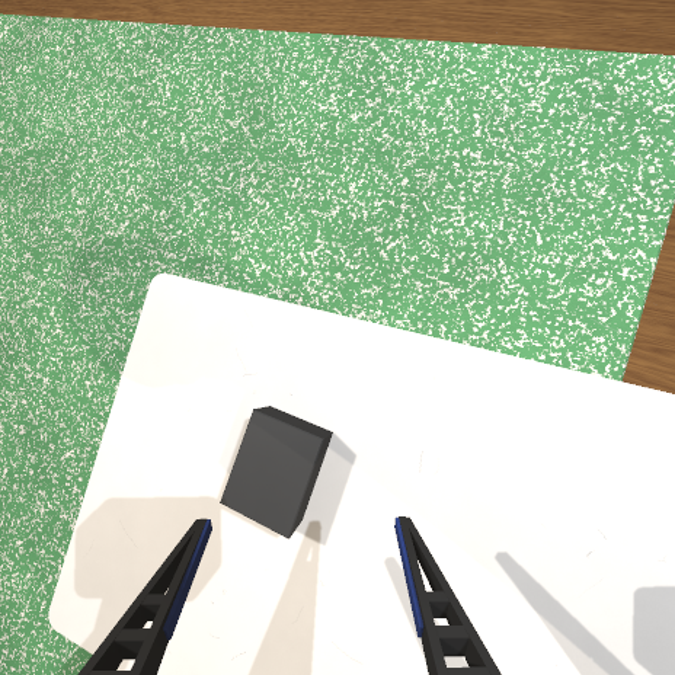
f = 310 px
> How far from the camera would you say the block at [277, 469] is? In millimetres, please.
roughly 171mm
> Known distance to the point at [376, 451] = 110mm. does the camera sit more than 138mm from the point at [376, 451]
no
